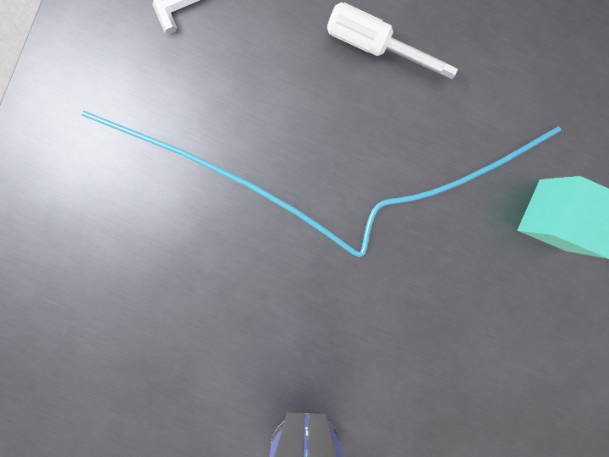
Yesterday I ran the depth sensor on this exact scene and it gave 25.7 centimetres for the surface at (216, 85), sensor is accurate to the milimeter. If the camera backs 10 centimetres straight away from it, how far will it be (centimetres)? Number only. 35.7
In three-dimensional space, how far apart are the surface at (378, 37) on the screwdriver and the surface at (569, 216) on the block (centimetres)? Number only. 15.6
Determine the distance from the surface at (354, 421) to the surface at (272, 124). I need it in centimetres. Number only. 21
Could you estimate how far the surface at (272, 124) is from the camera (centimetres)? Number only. 26
